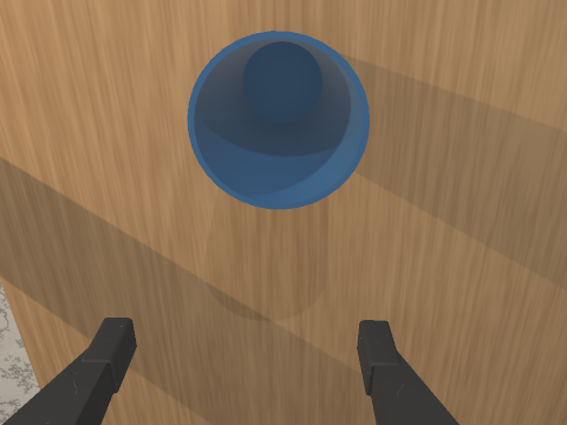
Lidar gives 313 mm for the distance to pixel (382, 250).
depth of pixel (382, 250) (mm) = 313
